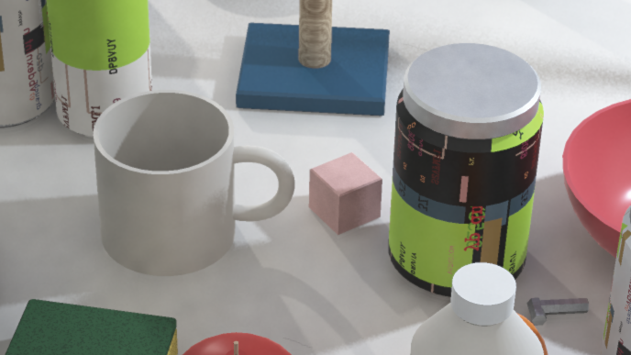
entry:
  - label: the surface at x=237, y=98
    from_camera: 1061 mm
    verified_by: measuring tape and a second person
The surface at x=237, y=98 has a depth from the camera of 1061 mm.
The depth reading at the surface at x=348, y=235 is 976 mm.
